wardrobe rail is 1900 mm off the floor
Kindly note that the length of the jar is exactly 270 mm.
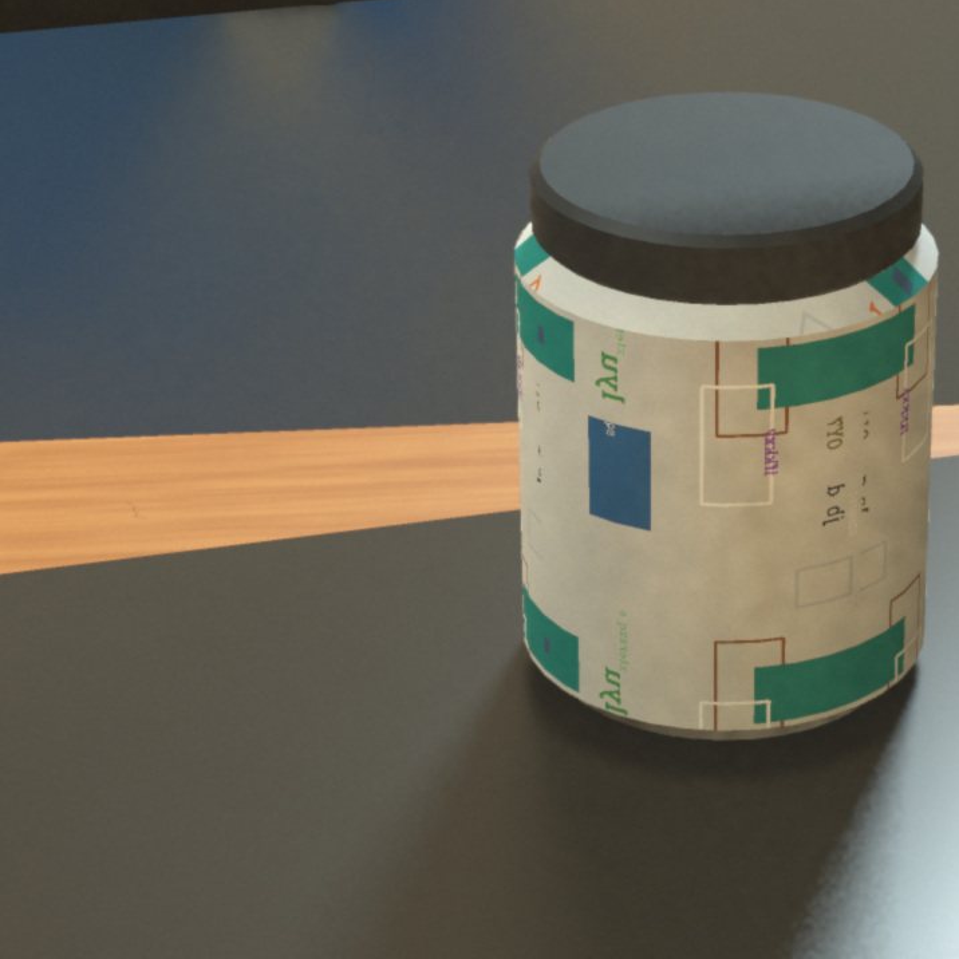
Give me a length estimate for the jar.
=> 270 mm.
